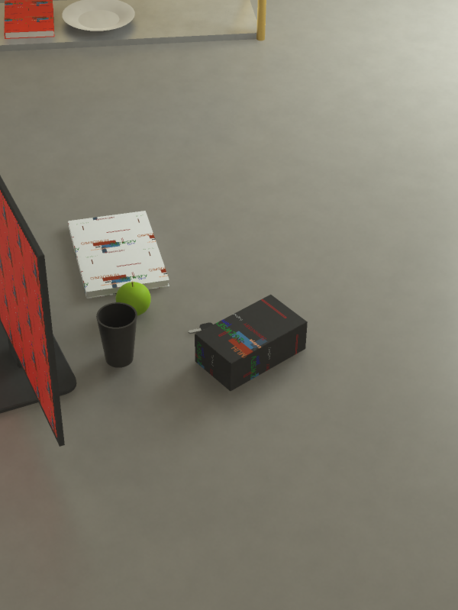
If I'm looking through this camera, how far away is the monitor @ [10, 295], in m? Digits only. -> 1.84
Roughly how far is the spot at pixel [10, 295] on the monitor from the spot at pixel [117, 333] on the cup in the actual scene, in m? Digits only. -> 0.21
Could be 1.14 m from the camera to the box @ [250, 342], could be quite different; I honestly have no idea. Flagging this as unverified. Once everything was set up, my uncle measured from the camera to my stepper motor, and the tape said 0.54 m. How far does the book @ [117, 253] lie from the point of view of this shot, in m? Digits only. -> 2.25
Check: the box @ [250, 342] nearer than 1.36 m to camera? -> no
